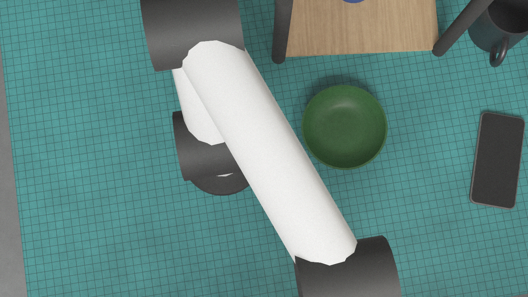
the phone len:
14 centimetres.
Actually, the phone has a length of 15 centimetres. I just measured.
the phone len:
15 centimetres.
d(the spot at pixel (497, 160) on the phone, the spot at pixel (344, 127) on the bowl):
25 centimetres.
